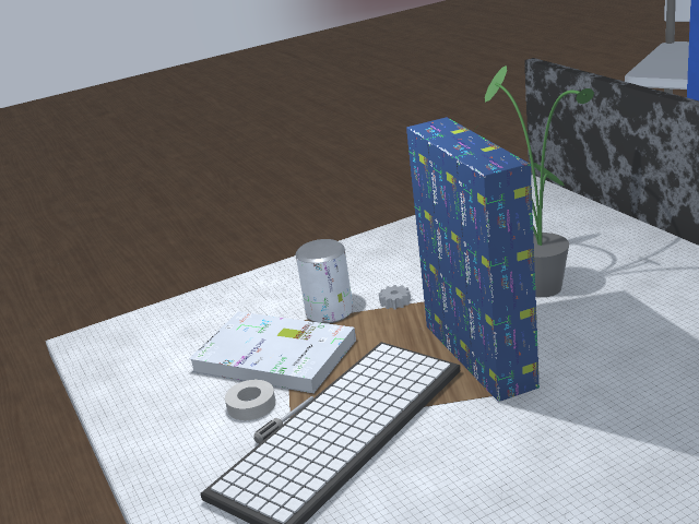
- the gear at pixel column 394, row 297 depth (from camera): 138.5 centimeters
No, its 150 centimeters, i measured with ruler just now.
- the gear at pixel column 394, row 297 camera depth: 150 centimeters
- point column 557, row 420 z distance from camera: 119 centimeters
